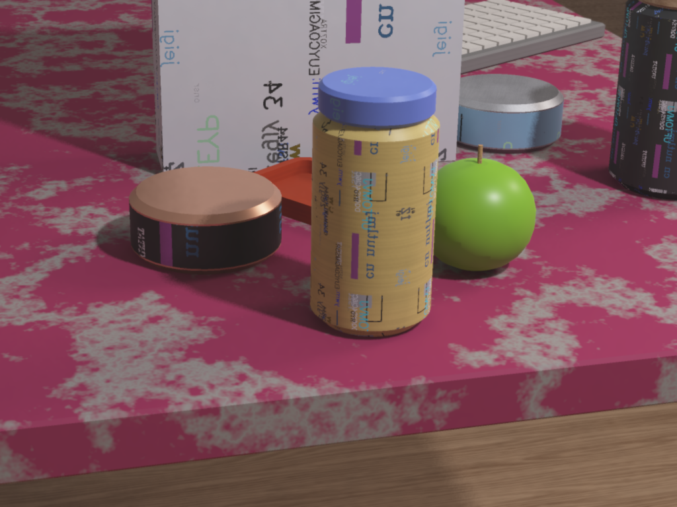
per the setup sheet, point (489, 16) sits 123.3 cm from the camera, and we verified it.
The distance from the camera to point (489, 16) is 123.3 cm.
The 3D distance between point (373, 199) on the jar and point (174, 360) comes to 12.1 cm.
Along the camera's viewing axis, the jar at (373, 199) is 63.3 cm out.
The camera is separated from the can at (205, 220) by 71.8 cm.
